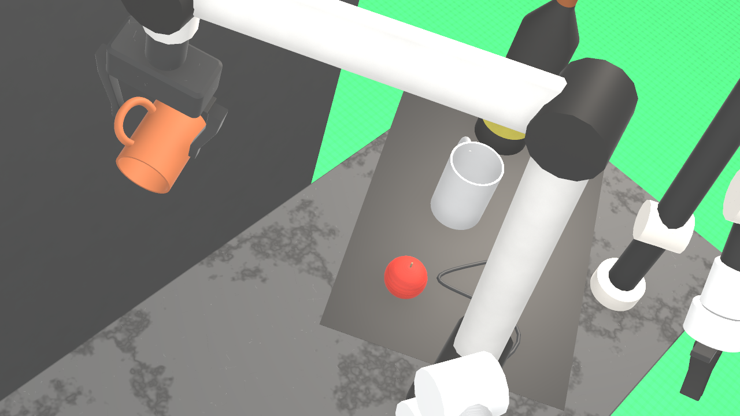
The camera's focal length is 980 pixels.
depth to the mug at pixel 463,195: 1.4 meters
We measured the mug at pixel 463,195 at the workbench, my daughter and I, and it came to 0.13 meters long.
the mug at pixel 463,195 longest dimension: 0.13 meters
